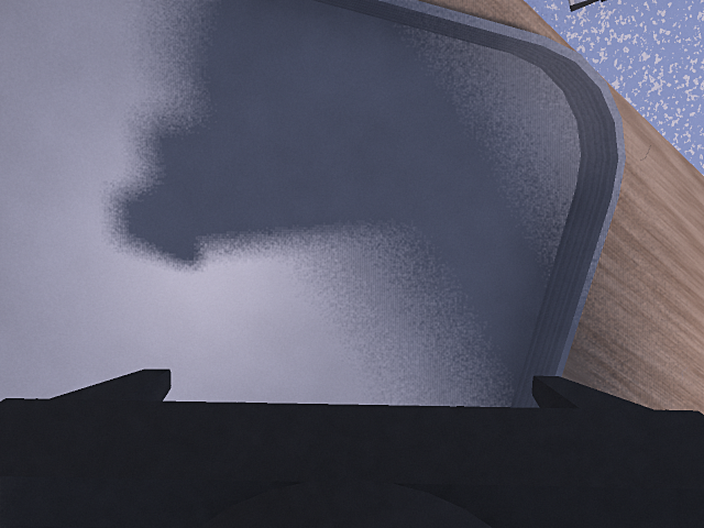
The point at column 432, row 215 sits 19.5 centimetres from the camera.
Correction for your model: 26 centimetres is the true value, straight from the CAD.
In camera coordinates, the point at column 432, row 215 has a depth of 26 centimetres.
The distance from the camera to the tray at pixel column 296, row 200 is 24.5 centimetres.
